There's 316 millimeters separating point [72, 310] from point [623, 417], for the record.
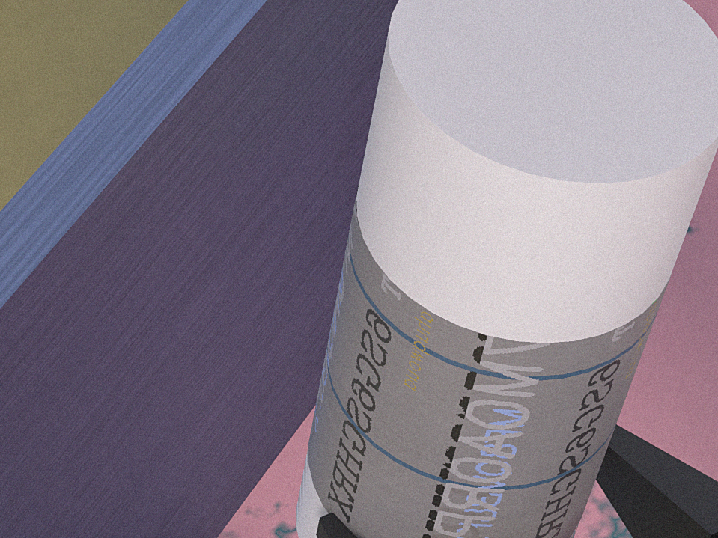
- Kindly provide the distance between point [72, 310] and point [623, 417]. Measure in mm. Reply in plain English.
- The distance from point [72, 310] to point [623, 417] is 316 millimeters.
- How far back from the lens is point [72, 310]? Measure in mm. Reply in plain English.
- The camera sees point [72, 310] at a depth of 595 millimeters.
